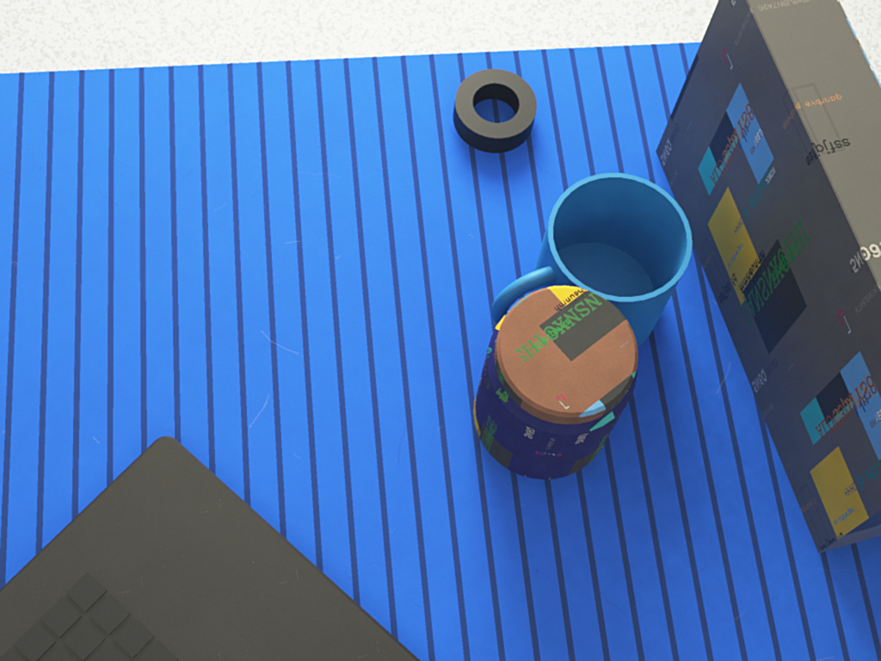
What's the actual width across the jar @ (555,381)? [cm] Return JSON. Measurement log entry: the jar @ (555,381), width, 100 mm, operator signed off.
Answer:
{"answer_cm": 10}
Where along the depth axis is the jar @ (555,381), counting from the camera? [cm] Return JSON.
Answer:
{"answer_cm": 82.2}
